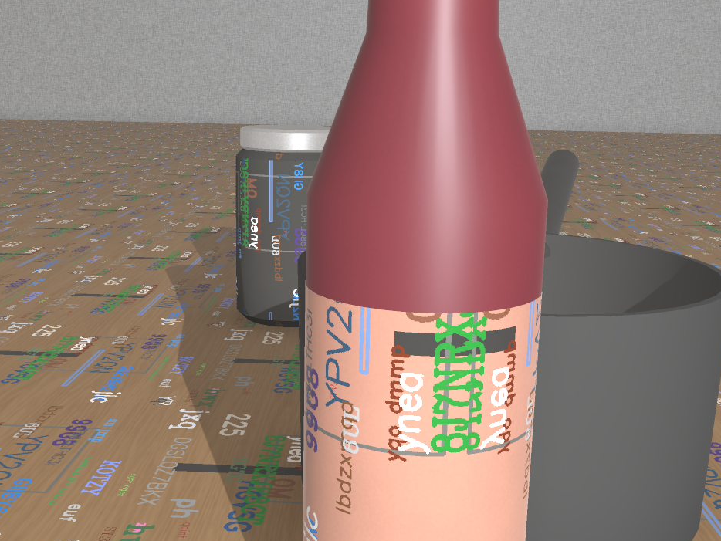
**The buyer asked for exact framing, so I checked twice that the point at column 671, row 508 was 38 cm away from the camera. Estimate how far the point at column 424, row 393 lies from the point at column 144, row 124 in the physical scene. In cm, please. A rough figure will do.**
approximately 411 cm

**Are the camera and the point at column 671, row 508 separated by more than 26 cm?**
yes

